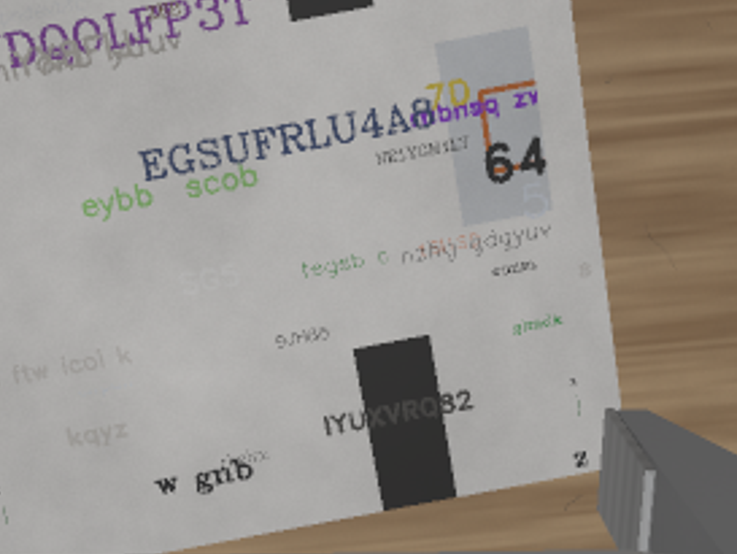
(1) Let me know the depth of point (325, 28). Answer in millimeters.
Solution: 284 millimeters
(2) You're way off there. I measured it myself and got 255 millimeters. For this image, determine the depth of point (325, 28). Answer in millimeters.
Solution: 255 millimeters
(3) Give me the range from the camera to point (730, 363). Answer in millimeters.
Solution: 298 millimeters
